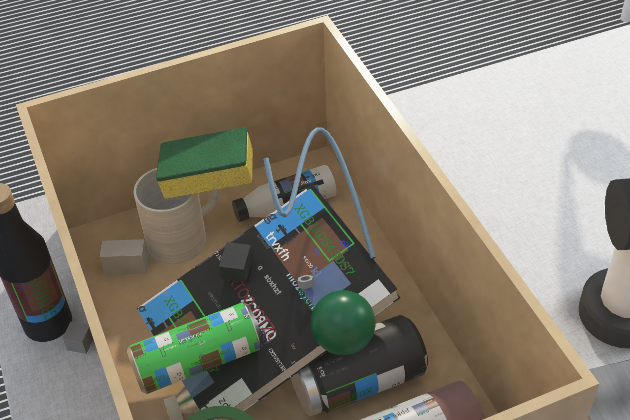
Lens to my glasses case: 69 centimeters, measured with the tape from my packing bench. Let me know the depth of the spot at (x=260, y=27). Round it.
258 centimeters, roughly.

